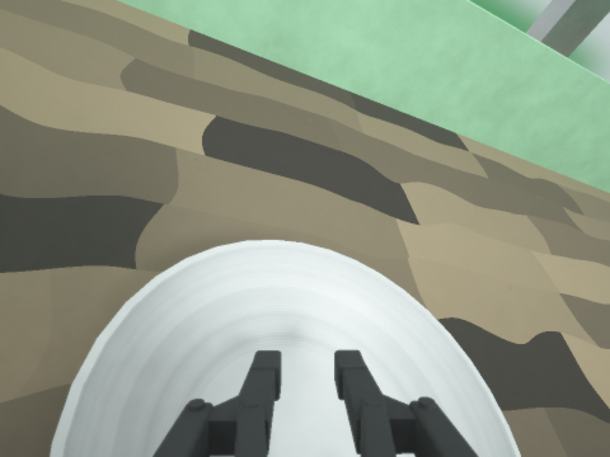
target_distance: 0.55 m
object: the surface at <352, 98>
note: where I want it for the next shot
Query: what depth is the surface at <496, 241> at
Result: about 0.377 m
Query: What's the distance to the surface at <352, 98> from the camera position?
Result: about 0.464 m
